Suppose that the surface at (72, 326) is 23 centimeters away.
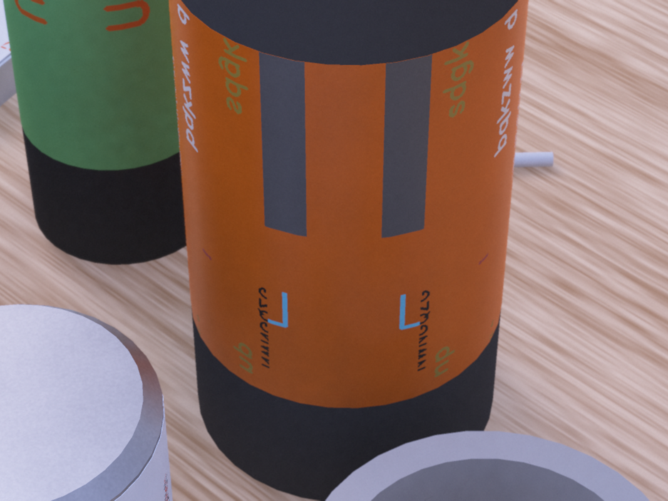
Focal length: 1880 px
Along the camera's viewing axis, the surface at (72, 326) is 23 centimeters out.
